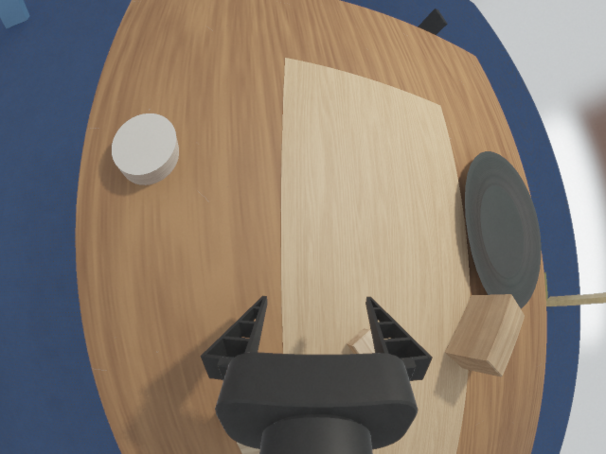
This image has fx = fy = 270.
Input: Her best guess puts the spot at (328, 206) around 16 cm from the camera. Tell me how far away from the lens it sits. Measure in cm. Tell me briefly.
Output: Somewhere near 23.7 cm.
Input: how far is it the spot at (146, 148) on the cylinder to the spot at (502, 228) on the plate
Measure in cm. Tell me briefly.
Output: Looks like 43.6 cm.
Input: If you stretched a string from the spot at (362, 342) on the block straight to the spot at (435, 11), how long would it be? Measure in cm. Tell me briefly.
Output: Looks like 182.6 cm.
